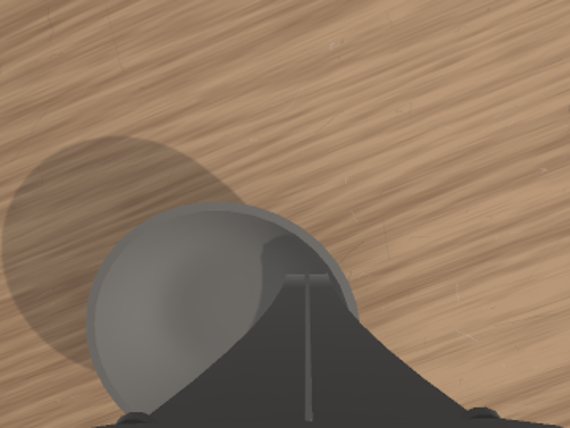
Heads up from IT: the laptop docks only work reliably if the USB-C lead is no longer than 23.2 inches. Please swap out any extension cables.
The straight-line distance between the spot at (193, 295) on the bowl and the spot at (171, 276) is 0.4 inches.
